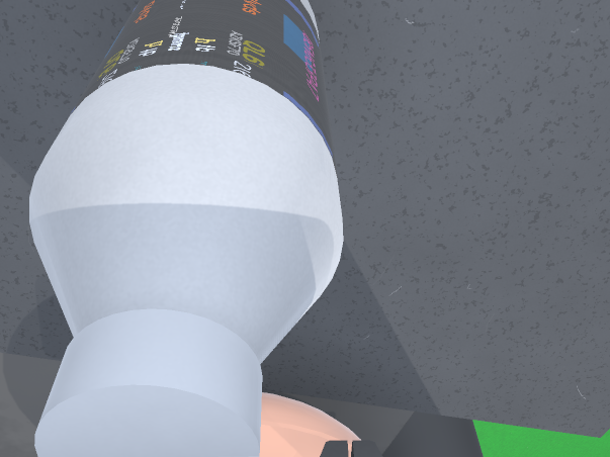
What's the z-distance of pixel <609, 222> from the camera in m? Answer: 0.255 m
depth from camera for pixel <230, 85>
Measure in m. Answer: 0.109 m
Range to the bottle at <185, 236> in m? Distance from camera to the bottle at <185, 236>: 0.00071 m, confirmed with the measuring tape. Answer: 0.00071 m can't be right. It looks like about 0.091 m.
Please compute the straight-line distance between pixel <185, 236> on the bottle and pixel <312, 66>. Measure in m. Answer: 0.073 m
